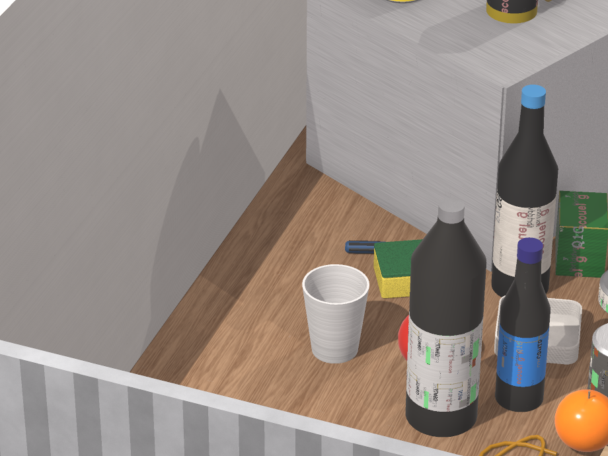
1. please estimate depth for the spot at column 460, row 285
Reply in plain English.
2.65 meters from the camera.
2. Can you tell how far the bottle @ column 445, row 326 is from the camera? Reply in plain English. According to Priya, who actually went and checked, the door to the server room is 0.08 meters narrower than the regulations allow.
The camera is 2.68 meters from the bottle @ column 445, row 326.
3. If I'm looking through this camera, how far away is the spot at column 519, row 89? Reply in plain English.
It's 2.91 meters away.
